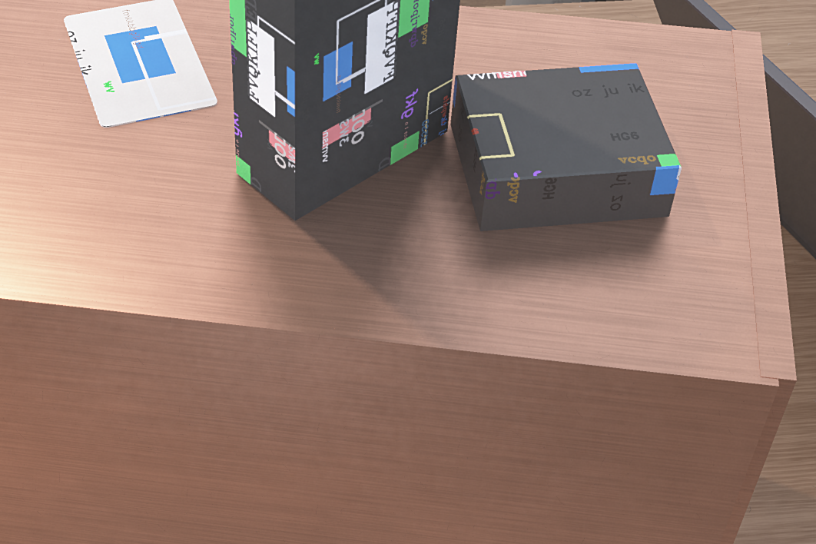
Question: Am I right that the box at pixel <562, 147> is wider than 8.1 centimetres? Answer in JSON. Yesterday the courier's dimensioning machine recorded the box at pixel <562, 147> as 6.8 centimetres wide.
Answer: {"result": false}

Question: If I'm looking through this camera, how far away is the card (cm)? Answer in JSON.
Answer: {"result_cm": 53.1}

